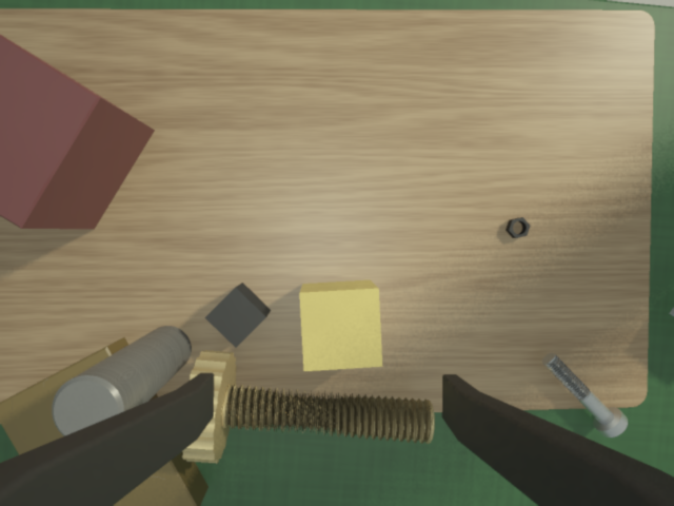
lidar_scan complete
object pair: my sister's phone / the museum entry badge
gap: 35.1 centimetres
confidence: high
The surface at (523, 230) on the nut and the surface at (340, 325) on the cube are 10.7 centimetres apart.
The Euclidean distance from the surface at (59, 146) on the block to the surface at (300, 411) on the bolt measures 14.4 centimetres.
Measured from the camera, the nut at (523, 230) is 23.3 centimetres away.
